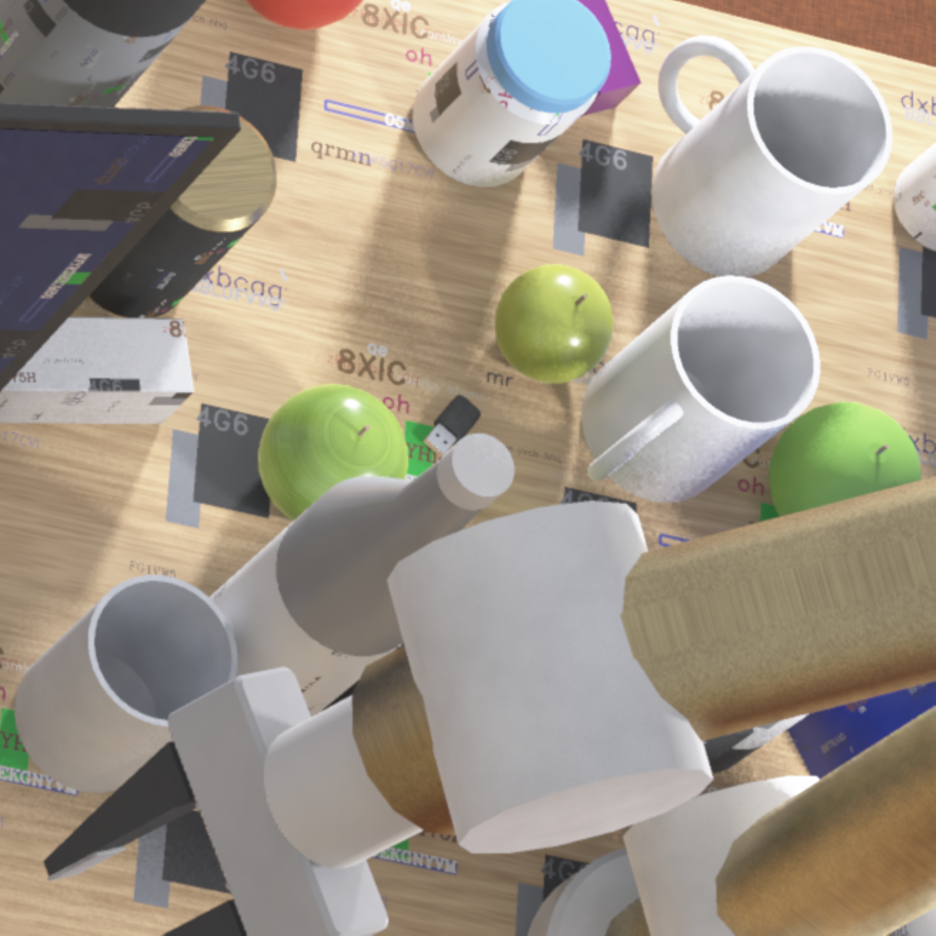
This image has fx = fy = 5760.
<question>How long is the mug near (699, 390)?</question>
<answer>About 13 cm.</answer>
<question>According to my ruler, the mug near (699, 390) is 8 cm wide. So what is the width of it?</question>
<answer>8 cm</answer>
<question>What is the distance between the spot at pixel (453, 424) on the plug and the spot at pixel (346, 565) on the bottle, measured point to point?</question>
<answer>It comes to 29 cm.</answer>
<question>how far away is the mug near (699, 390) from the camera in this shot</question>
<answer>The depth is 299 cm.</answer>
